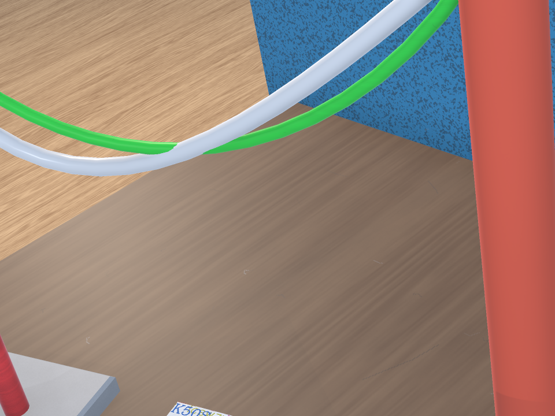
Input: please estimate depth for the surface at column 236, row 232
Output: 753mm
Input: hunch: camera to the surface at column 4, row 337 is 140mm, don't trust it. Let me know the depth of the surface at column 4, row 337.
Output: 698mm
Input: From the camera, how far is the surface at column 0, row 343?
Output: 583mm
